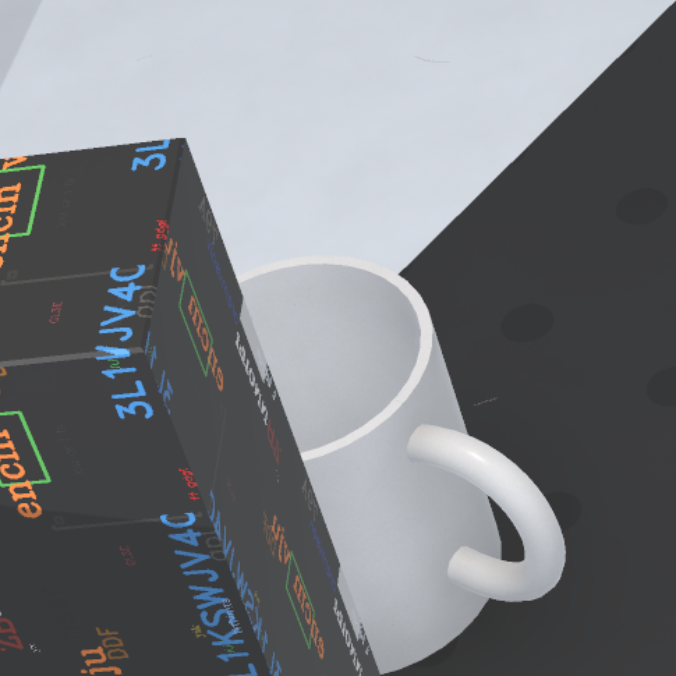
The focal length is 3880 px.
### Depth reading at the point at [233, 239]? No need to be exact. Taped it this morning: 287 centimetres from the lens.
287 centimetres

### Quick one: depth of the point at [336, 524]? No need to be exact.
around 113 centimetres

